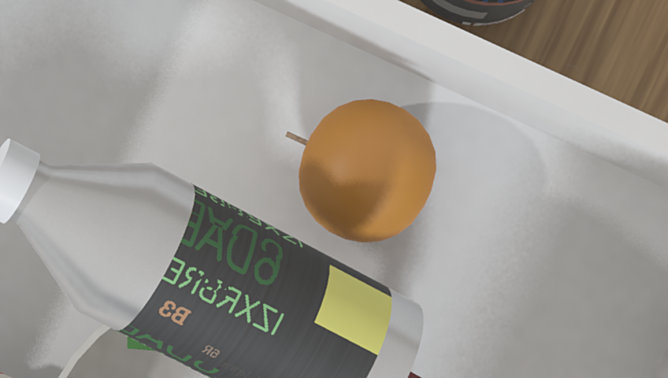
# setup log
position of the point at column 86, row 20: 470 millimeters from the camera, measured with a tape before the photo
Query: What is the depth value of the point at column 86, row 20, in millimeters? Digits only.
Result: 470
